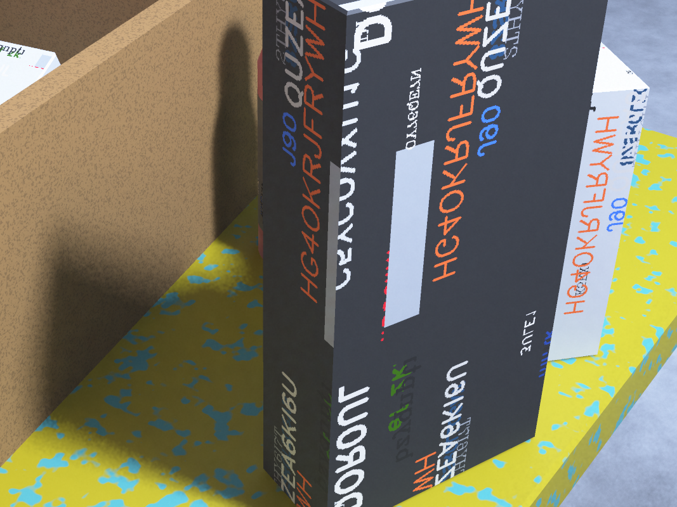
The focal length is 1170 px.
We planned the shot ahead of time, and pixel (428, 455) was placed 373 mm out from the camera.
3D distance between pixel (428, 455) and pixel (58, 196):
145 mm.
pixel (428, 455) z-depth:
373 mm.
